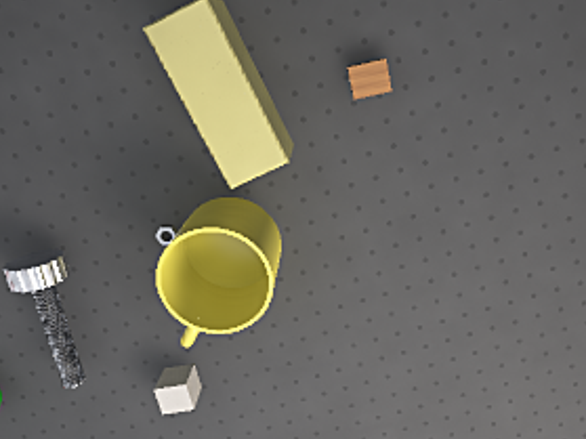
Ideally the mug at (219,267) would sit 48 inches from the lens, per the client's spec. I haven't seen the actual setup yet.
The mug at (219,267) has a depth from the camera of 20 inches.
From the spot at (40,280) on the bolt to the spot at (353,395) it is 12 inches.
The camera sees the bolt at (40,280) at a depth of 19 inches.
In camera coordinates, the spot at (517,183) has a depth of 18 inches.
